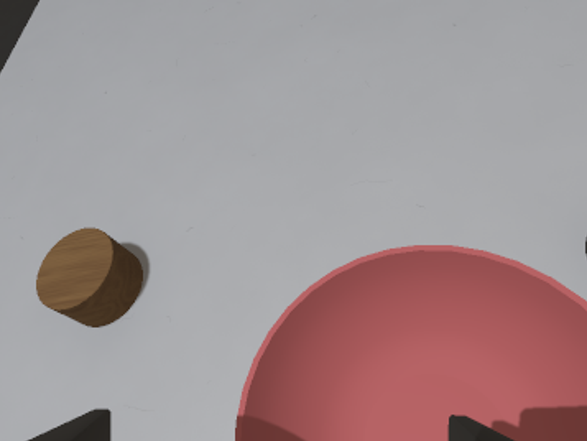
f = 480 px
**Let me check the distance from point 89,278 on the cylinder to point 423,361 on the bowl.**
20.8 centimeters

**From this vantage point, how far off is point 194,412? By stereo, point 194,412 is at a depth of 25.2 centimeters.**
25.2 centimeters

